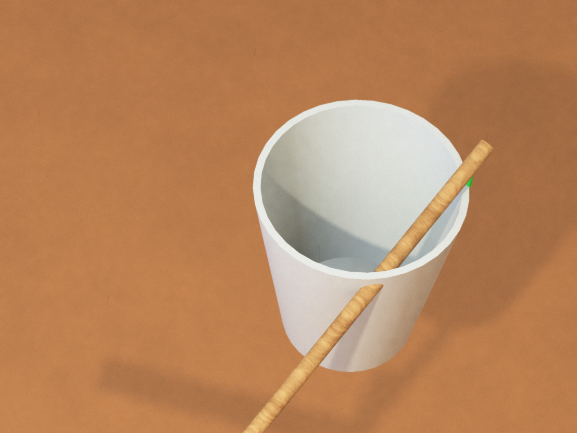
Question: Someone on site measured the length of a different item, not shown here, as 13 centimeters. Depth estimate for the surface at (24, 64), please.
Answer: 116 centimeters

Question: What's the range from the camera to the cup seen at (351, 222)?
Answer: 67 centimeters

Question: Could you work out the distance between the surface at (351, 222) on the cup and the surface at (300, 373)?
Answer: 12 centimeters

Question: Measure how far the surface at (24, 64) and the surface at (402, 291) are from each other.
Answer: 64 centimeters

